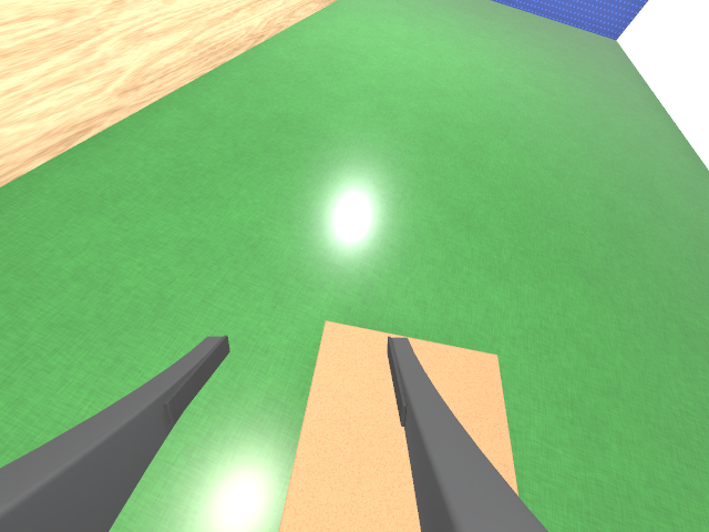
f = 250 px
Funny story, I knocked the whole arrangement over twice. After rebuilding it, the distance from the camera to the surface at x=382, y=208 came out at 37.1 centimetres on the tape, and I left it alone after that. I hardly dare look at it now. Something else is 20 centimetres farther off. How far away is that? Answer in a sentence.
That would be 57.1 centimetres.
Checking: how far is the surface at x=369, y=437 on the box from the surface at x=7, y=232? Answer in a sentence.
Taking depth into account, the surface at x=369, y=437 on the box and the surface at x=7, y=232 are 41.9 centimetres apart.
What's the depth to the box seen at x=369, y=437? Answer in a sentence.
The distance from the camera to the box seen at x=369, y=437 is 19.3 centimetres.
